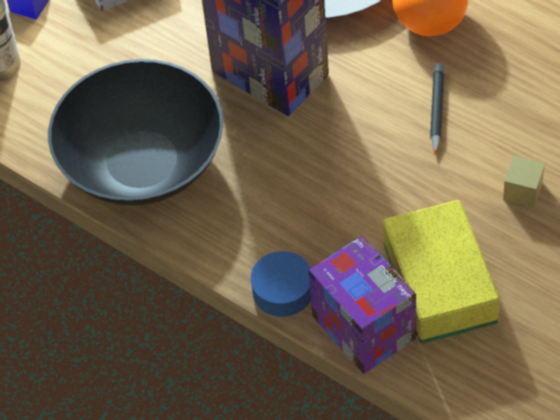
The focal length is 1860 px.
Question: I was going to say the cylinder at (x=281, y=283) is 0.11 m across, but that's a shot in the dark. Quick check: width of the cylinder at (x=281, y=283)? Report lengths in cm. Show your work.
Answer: Distance from the camera ~ 164.6 cm
Opposite edges: (251, 283), (309, 283)
Span in pixels = 309 - 251 = 58 px
Real span = distance from the camera * span in pixels / focal length = 164.6 * 58 / 1860 = 5.1 cm
